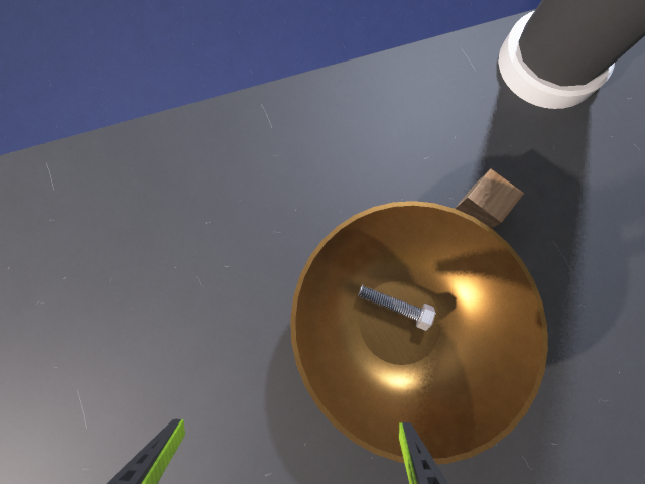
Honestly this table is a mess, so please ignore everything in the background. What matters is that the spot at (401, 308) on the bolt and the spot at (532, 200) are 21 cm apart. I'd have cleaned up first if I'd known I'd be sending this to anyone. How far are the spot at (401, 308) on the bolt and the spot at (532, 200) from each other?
21 cm
